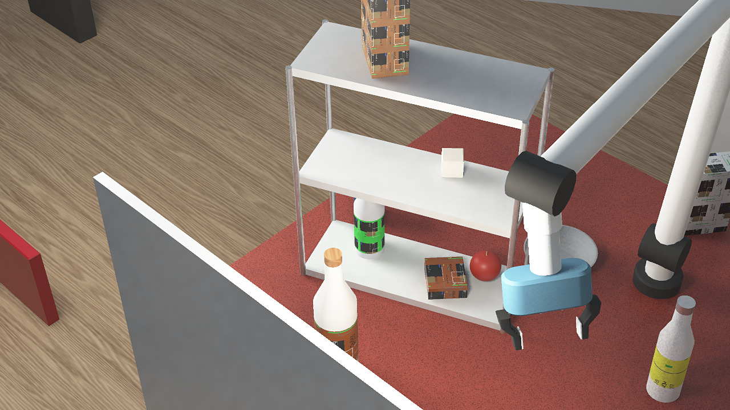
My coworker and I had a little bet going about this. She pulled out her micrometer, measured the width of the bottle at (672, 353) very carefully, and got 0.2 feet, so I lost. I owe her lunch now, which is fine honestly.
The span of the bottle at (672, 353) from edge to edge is 0.2 feet.
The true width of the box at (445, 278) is 0.3 feet.
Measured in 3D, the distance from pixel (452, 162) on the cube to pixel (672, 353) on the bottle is 1.8 feet.
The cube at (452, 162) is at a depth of 6.9 feet.
